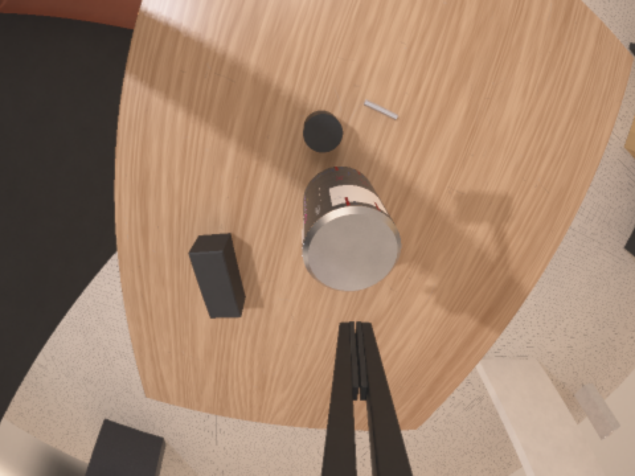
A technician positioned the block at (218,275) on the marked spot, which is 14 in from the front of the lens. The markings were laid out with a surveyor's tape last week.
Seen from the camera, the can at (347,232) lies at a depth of 9.6 in.
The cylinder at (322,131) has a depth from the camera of 11.3 in.
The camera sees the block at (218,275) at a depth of 14 in.
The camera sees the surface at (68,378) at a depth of 66.9 in.
